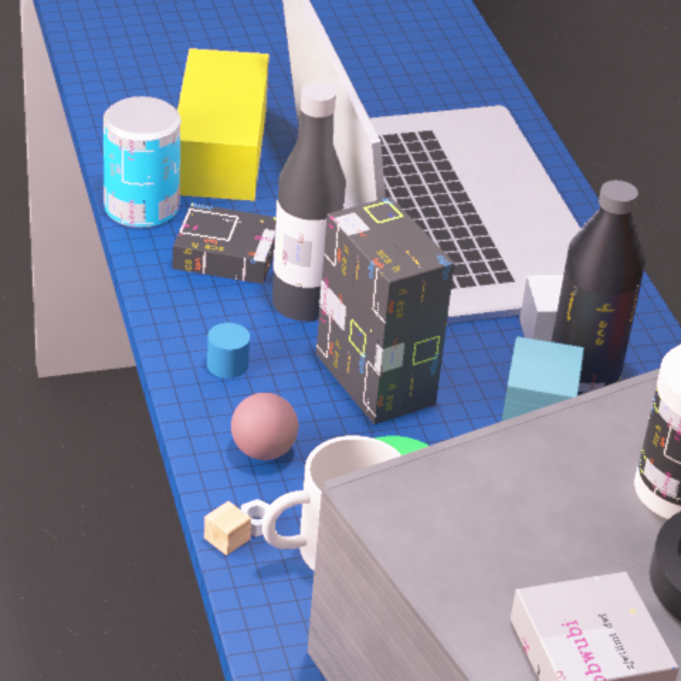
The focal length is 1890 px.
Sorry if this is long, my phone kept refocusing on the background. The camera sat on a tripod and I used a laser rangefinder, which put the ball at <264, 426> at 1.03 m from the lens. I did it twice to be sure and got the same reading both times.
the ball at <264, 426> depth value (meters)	1.03
